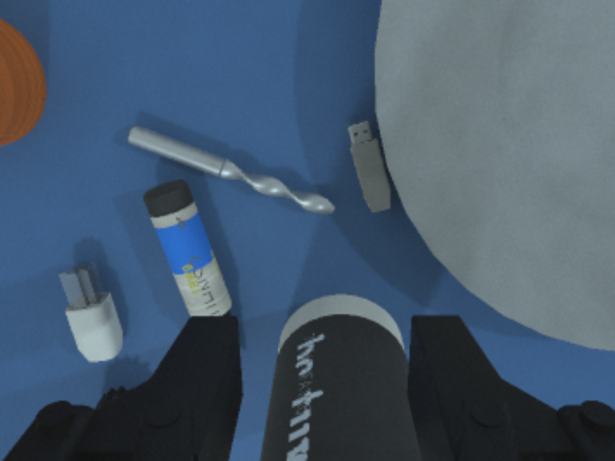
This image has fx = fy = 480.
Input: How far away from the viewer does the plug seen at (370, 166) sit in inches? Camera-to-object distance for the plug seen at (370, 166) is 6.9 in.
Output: 6.9 in
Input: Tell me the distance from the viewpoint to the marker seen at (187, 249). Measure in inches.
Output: 7.1 in
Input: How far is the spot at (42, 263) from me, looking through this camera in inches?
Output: 8 in
